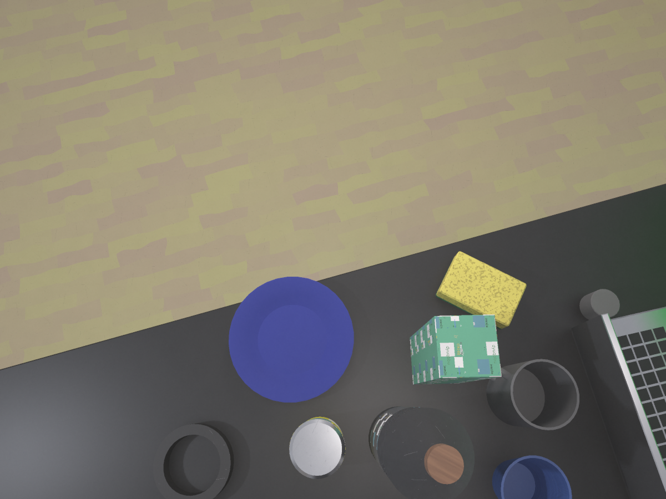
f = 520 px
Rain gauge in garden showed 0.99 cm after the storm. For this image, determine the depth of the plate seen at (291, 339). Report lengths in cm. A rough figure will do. 76
